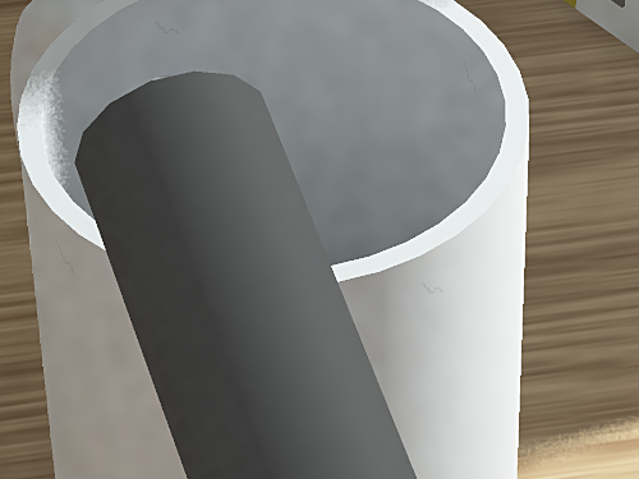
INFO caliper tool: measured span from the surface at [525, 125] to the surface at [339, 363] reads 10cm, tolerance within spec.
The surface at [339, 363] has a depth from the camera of 33cm.
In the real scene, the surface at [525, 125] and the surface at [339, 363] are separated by 10cm, point to point.
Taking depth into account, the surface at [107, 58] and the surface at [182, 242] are 11cm apart.
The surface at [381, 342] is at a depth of 41cm.
